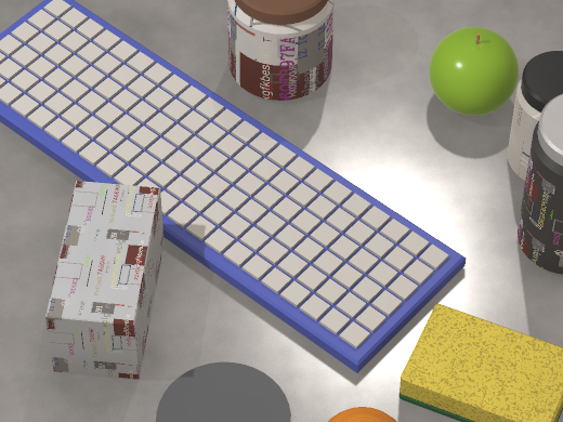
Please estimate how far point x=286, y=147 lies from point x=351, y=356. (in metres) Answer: 0.2m
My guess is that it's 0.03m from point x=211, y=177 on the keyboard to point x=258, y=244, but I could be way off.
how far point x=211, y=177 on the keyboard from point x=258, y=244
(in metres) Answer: 0.07m
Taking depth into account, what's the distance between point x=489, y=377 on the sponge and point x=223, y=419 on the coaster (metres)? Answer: 0.19m
